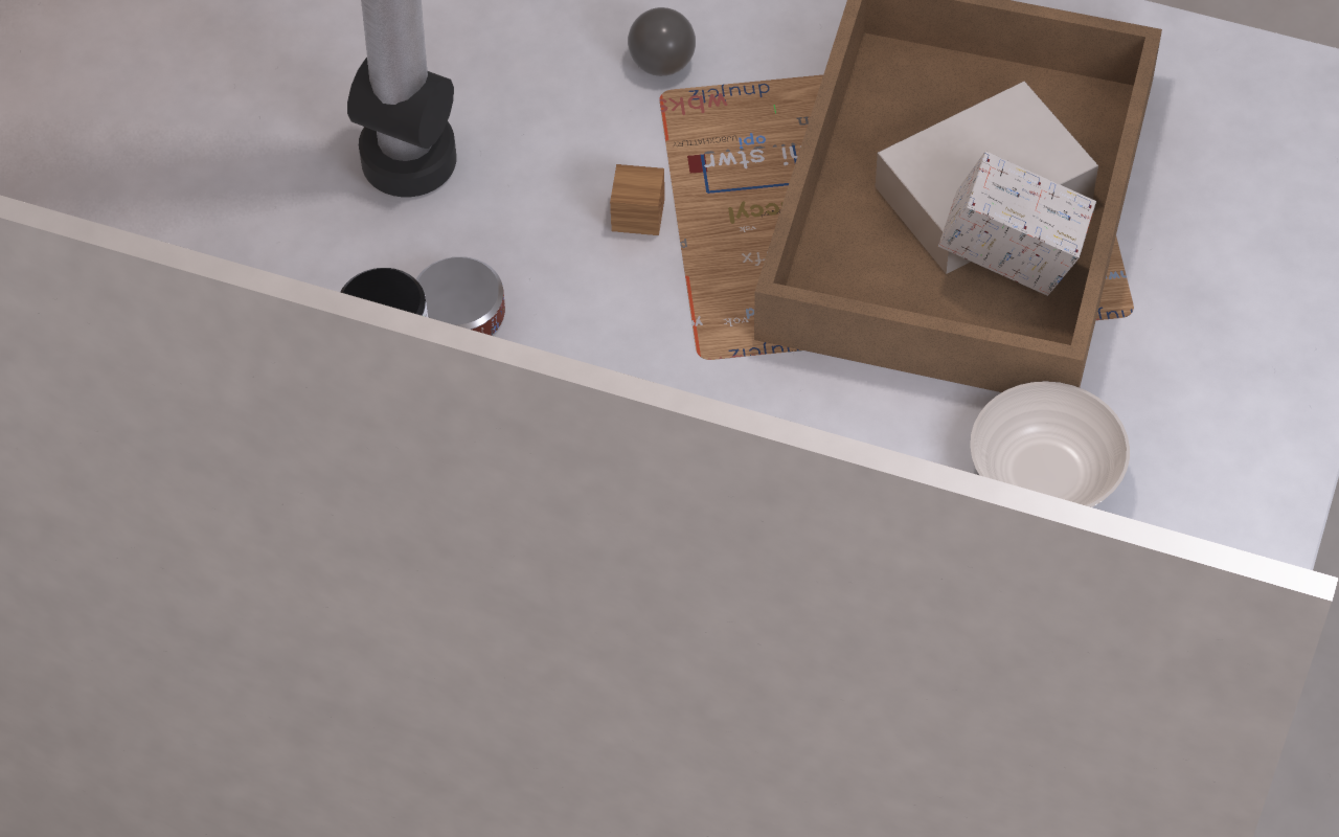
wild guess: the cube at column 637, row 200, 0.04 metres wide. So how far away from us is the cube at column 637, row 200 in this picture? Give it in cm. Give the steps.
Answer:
Actual size ≈ 4.9 cm
Opposite edges: (611, 197), (663, 202)
Apparent size = √((663 - 611)² + (202 - 197)²) = 52 px
Focal length ≈ 2990 px
Distance from the camera = focal length × actual size / apparent size = 2990 × 4.9 / 52 = 281.8 cm
